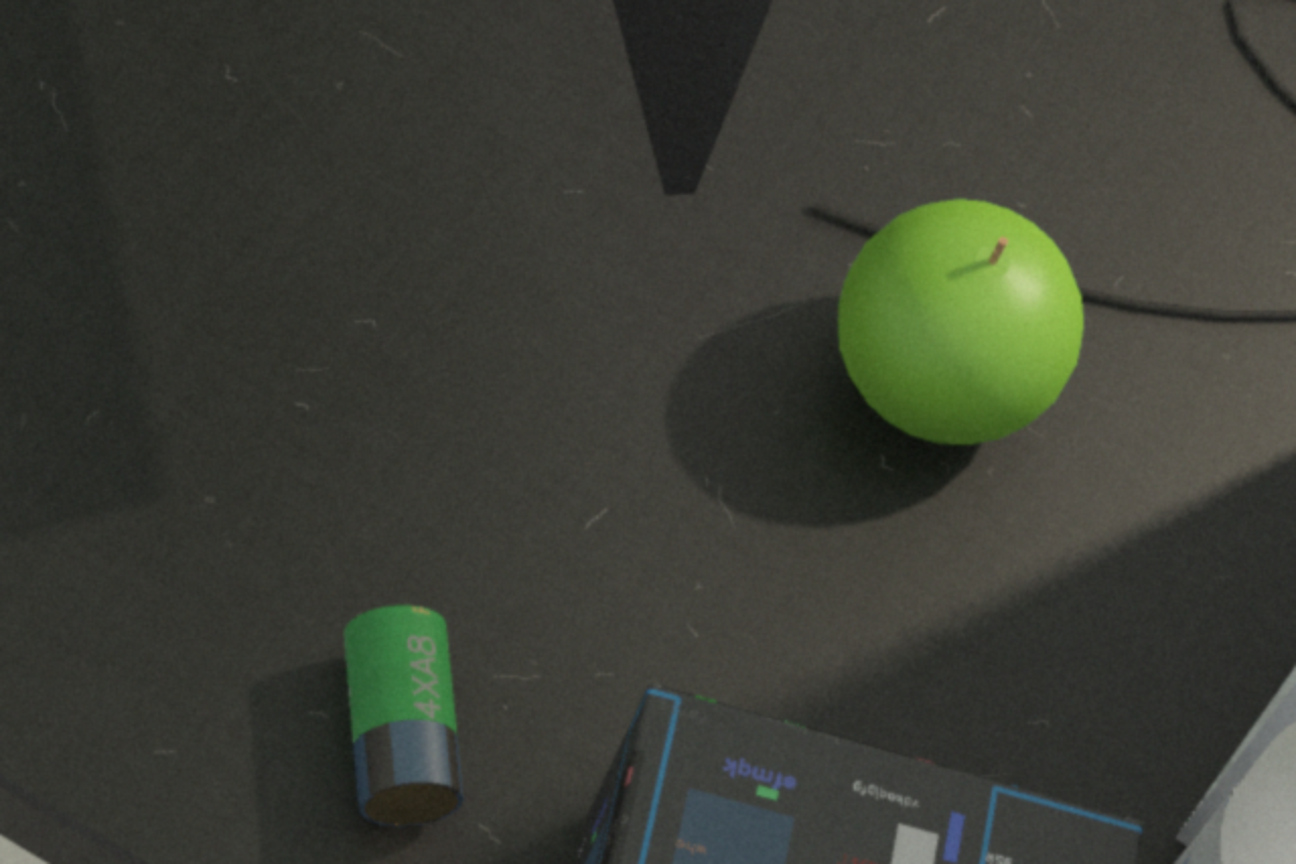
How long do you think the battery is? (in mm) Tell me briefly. 55 mm or so.
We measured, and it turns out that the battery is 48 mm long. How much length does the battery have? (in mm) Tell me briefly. 48 mm end to end.
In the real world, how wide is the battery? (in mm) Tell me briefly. 22 mm wide.
